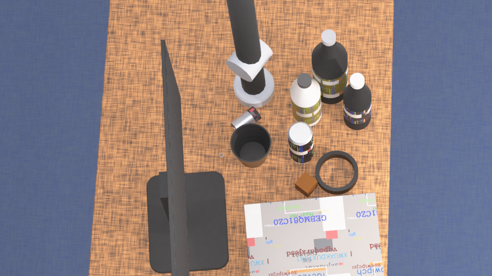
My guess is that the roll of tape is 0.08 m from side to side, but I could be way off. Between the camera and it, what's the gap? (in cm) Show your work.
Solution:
Physical span ≈ 9.2 cm
Opposite edges: (315, 172), (358, 172)
Apparent span = 358 - 315 = 43 px
Focal length ≈ 1740 px
Distance from the camera = focal length × physical span / apparent span = 1740 × 9.2 / 43 = 372.3 cm
